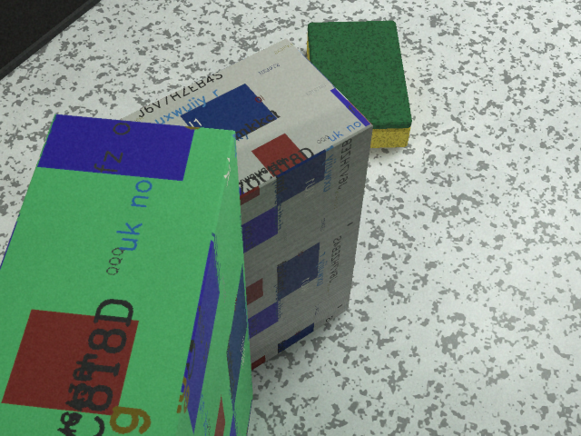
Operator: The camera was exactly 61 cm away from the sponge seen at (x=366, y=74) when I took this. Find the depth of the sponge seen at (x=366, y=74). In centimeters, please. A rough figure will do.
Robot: 61 cm
